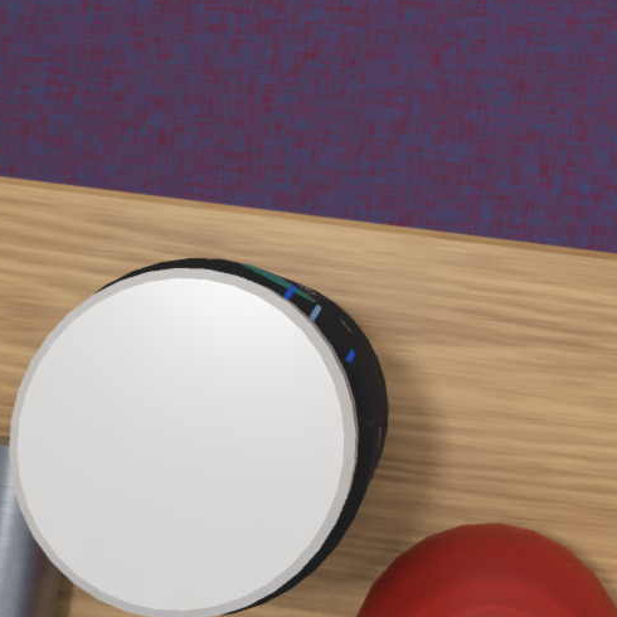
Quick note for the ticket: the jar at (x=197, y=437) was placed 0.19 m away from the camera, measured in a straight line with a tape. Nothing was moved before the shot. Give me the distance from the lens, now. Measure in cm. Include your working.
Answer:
Depth = 19.0 cm (your figure)
So the depth is 19.0 cm.
